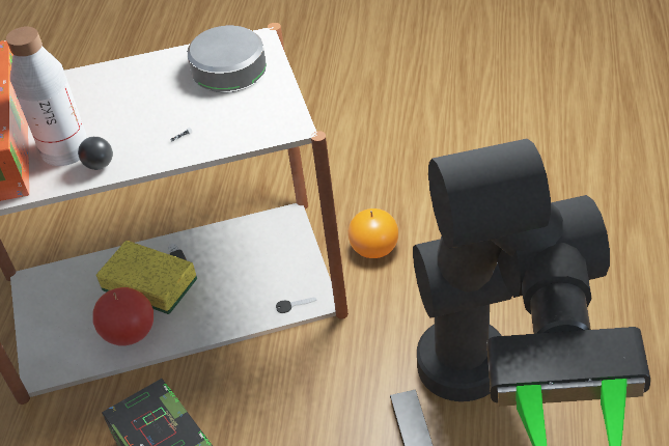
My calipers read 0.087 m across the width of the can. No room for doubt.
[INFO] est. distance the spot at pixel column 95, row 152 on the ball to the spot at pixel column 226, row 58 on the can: 0.198 m
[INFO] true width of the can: 0.087 m
